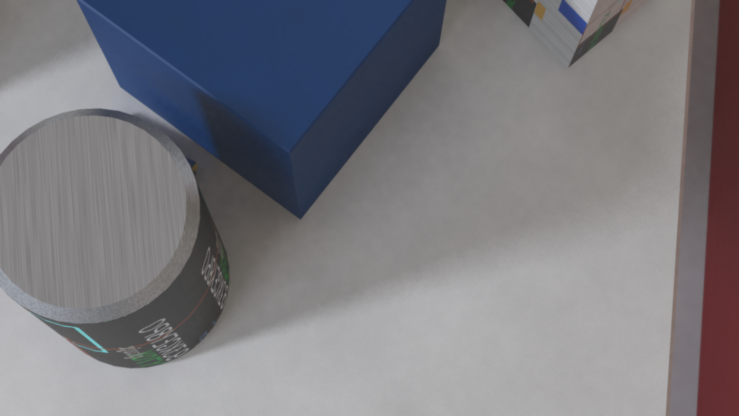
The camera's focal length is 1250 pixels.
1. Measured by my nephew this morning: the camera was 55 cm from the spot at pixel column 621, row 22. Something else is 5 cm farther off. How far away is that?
60 cm
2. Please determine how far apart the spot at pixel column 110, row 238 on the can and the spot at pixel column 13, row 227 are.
3.2 cm
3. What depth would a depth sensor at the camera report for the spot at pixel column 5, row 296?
51.7 cm
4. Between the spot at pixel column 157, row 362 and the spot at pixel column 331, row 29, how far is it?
15.3 cm
